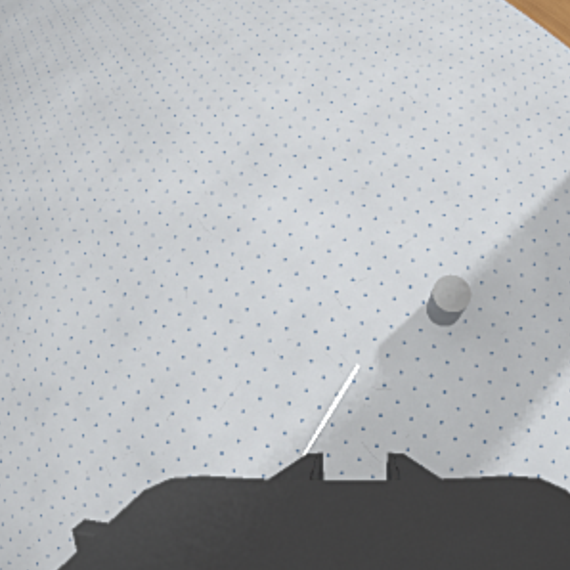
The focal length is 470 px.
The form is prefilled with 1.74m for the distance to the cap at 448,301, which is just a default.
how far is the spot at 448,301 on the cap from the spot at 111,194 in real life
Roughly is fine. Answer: 0.24m.
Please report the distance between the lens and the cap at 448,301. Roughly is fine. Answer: 0.23m.
